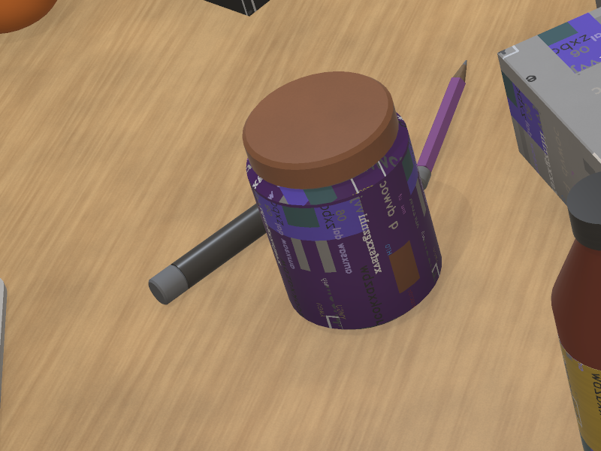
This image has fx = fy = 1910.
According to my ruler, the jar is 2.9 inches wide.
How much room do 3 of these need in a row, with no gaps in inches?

Going by the figure you gave, it's 8.7 inches.

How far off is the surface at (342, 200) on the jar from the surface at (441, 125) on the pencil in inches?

I get 6.3 inches.

